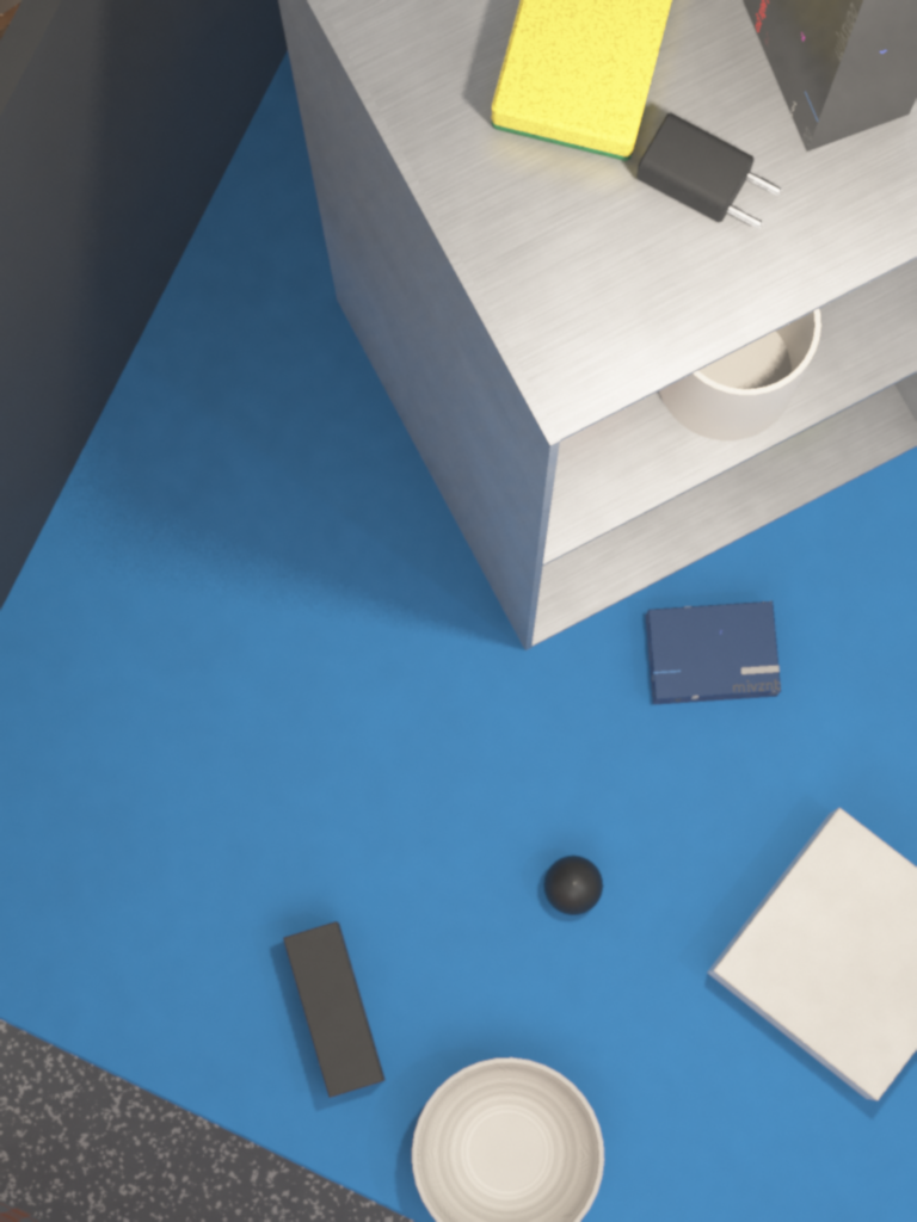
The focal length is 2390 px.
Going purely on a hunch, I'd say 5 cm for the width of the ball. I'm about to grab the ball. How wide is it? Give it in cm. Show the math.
Depth ≈ 169.4 cm
Opposite edges: (543, 885), (602, 885)
Span in the image = 602 - 543 = 59 px
Physical span = depth · span in the image / focal length = 169.4 · 59 / 2390 = 4.2 cm
